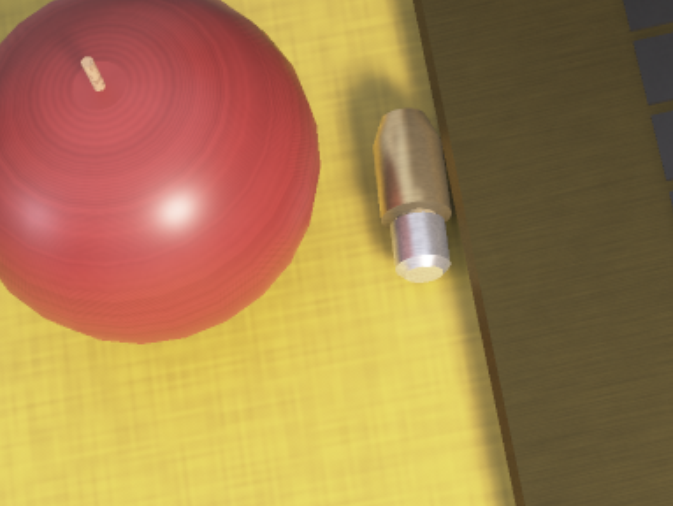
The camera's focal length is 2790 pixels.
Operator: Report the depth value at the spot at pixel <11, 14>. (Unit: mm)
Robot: 661 mm
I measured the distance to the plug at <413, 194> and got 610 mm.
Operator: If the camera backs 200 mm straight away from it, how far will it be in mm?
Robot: 810 mm
